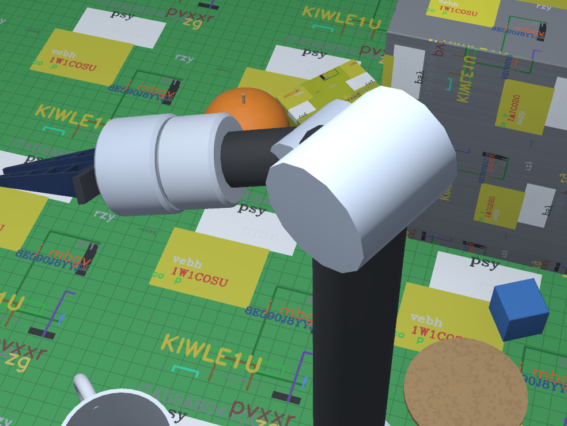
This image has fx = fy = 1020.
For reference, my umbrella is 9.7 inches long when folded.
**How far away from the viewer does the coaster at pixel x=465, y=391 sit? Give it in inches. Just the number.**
30.7

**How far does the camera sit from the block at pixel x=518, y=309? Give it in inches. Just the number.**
31.1

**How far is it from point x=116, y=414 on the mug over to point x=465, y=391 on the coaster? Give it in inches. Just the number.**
10.3

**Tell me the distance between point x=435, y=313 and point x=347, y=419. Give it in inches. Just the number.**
12.2

